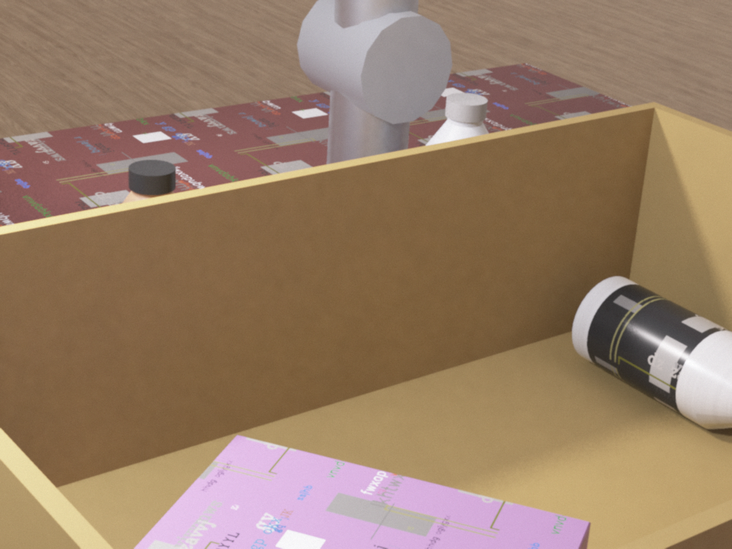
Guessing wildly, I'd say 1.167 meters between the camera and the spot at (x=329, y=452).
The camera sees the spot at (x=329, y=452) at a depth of 0.912 meters.
